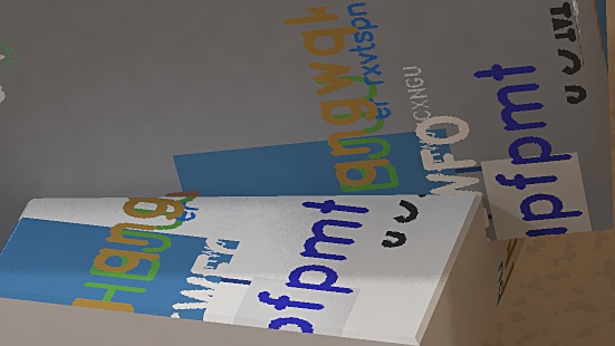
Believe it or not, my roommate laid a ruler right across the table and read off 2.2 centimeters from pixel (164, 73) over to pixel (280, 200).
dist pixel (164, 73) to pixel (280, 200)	2.2 centimeters.
